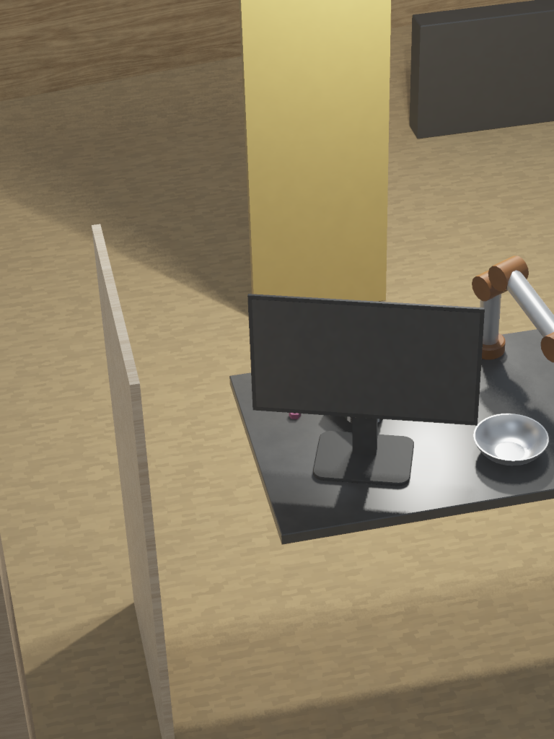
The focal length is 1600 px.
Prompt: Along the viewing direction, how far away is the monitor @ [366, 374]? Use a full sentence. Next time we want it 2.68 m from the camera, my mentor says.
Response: In camera coordinates, the monitor @ [366, 374] has a depth of 3.49 m.

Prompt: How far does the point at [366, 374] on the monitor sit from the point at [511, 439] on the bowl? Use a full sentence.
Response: A straight line from the point at [511, 439] on the bowl to the point at [366, 374] on the monitor would be 0.42 m long.

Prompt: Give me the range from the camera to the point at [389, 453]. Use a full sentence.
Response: The z-distance from the camera to the point at [389, 453] is 3.65 m.

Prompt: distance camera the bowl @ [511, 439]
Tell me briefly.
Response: The bowl @ [511, 439] sits 3.68 m from the camera.

